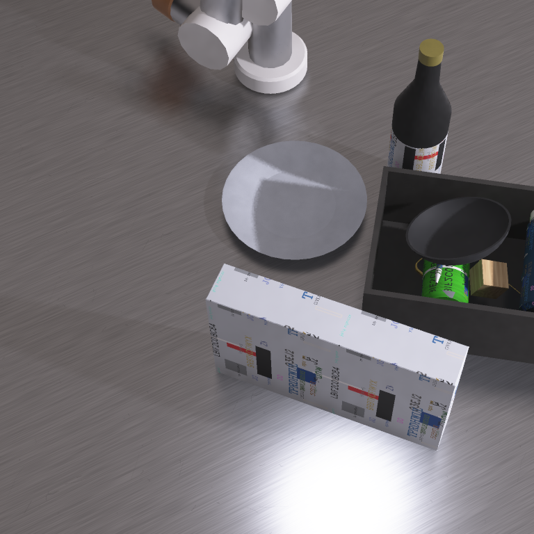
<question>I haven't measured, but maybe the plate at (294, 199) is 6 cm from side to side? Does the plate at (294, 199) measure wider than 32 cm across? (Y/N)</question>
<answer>N</answer>
